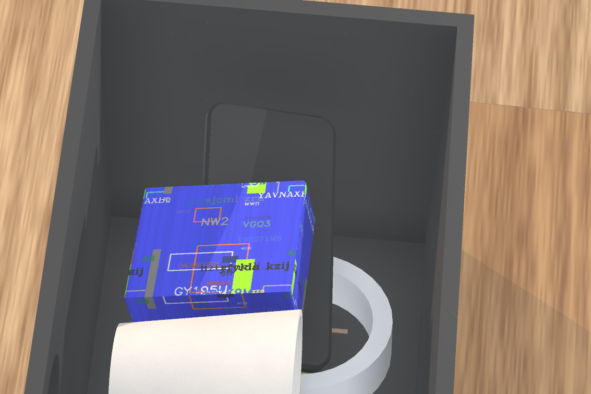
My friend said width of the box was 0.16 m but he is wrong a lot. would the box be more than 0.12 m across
no
